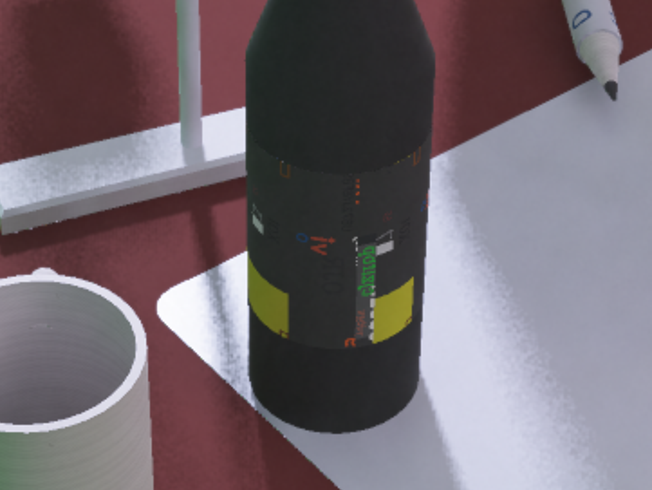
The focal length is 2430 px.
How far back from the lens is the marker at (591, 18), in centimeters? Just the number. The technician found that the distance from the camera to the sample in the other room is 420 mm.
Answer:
98.3
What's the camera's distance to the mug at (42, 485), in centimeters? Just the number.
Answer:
69.1
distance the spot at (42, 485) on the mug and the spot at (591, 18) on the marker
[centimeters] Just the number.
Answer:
38.3
